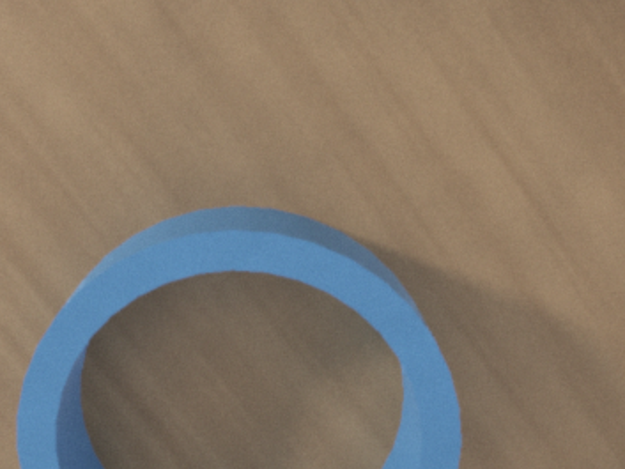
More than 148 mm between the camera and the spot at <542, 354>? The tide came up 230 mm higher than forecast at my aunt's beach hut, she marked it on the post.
yes

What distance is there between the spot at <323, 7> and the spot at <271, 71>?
about 17 mm

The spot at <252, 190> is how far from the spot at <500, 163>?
about 55 mm

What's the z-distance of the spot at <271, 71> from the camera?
about 183 mm

